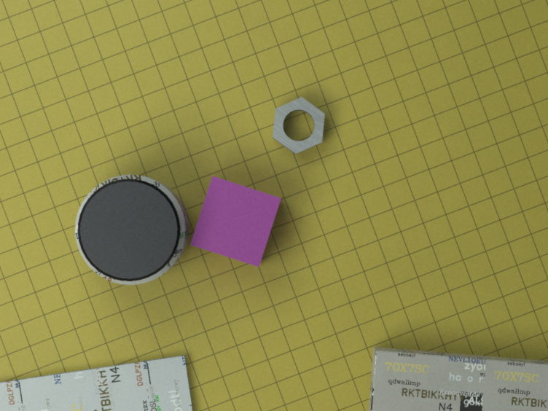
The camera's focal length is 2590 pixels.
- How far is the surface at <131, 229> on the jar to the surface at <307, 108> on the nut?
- 0.18 metres
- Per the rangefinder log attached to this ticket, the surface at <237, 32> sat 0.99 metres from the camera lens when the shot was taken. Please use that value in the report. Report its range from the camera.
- 0.99 metres
